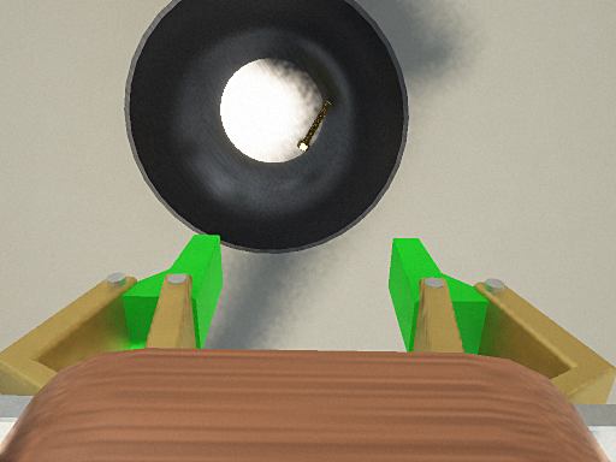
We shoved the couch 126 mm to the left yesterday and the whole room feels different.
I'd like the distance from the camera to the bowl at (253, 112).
347 mm.

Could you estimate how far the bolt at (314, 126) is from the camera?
344 mm.

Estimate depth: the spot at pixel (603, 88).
345 mm.

